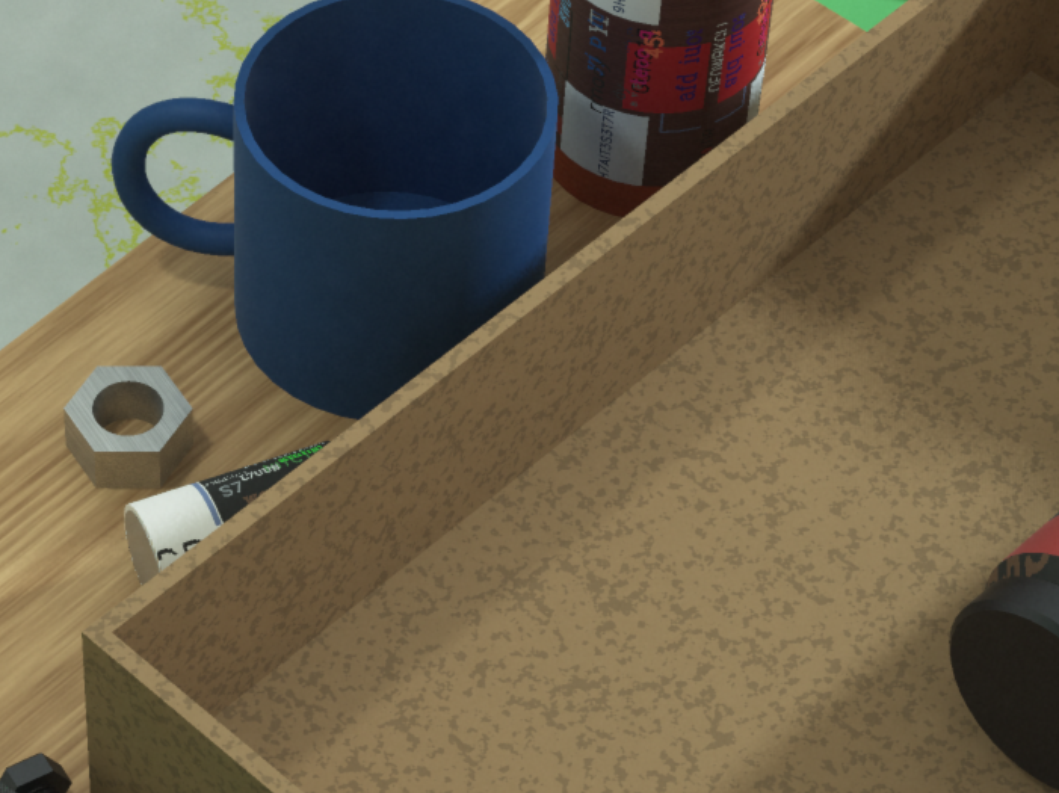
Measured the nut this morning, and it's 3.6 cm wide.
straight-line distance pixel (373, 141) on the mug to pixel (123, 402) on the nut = 11.4 cm
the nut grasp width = 3.6 cm
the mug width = 10.8 cm
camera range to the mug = 122.6 cm
